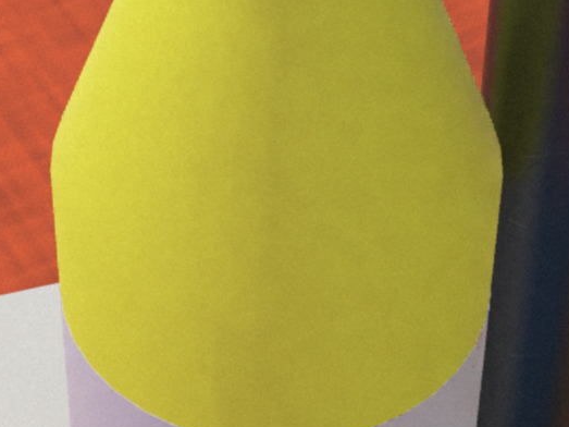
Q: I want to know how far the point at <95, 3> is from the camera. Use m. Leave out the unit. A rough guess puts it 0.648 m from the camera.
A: 0.566
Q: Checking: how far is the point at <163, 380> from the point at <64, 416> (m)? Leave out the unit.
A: 0.156
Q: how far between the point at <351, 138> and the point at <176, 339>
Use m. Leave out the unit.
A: 0.037
